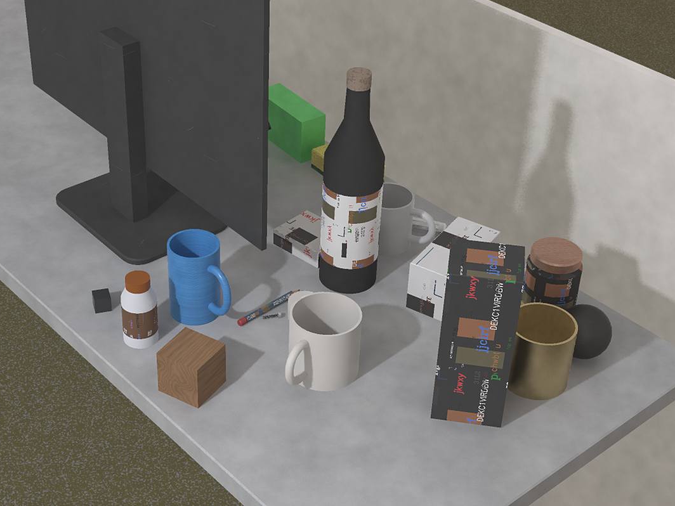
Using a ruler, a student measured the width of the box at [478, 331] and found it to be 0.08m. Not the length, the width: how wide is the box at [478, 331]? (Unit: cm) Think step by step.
Real span = 8.0 cm, as given
There's nothing to calculate: the width is 8.0 cm.
